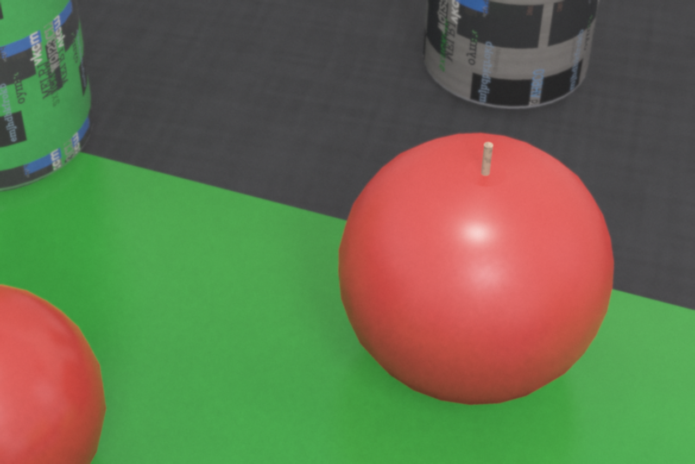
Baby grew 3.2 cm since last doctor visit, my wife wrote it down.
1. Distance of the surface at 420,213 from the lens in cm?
Around 37.3 cm.
